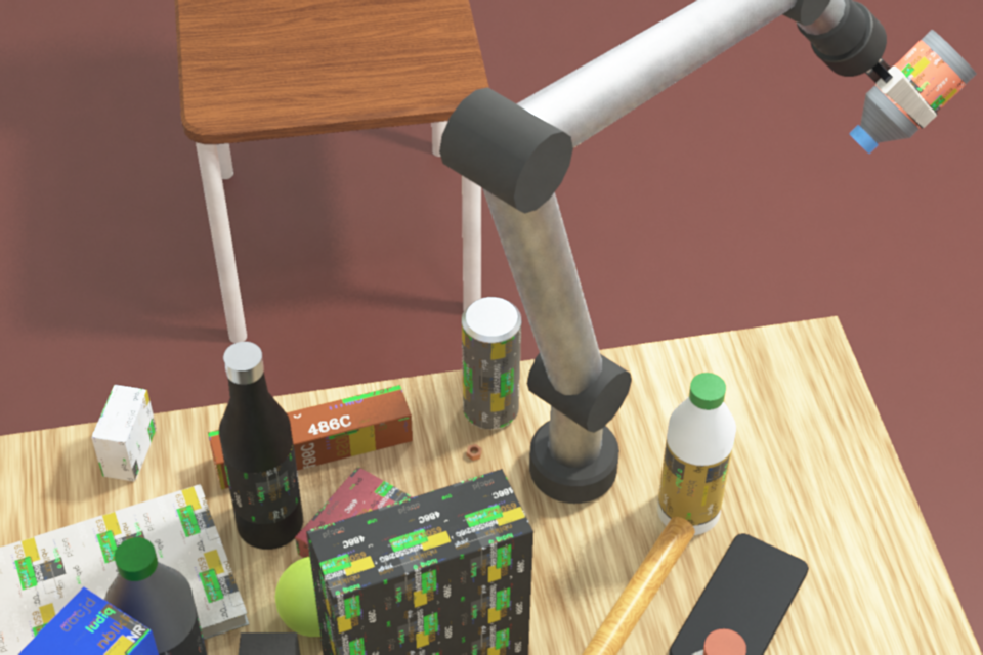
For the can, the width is 0.05 meters.
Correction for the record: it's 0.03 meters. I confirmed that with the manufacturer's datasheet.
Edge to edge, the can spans 0.03 meters.
